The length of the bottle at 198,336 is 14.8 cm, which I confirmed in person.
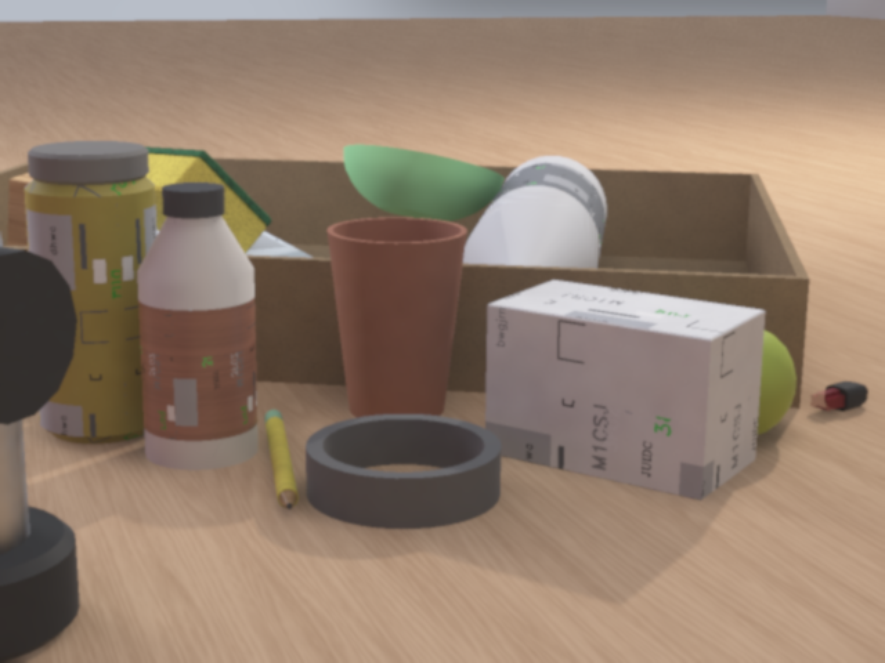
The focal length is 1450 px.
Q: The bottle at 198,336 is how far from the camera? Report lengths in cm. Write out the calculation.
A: True size ≈ 14.8 cm, as given
Opposite edges: (193, 182), (201, 468)
Apparent size = √((201 - 193)² + (468 - 182)²) = 286 px
Distance = focal length × true size / apparent size = 1450 × 14.8 / 286 = 75.0 cm
